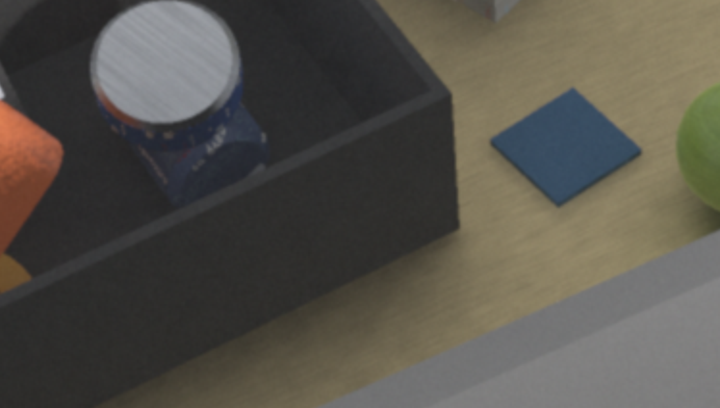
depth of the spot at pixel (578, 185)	6.4 feet
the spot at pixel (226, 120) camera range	6.2 feet
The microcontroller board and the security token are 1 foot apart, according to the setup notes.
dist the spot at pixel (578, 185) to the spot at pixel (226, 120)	0.7 feet
